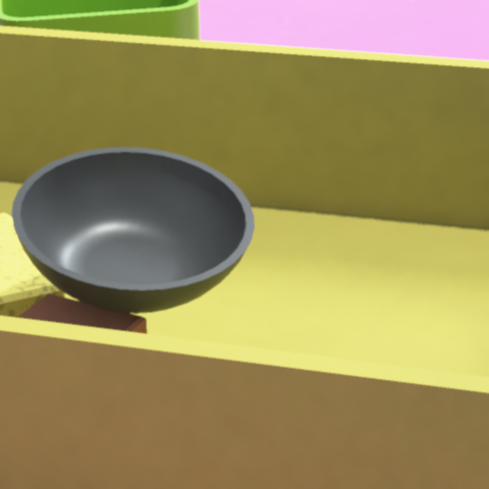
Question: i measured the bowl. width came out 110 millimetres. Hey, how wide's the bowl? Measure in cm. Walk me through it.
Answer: Physical size ≈ 11.0 cm, as given
So the width is 11.0 cm.
